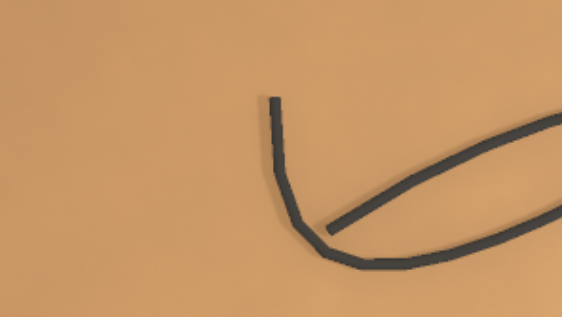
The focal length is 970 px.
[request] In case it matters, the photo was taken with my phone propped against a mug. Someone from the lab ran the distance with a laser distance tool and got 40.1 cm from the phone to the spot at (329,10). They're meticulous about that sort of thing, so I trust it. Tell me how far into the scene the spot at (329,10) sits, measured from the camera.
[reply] 40.1 cm
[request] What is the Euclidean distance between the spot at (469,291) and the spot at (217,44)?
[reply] 14.1 cm
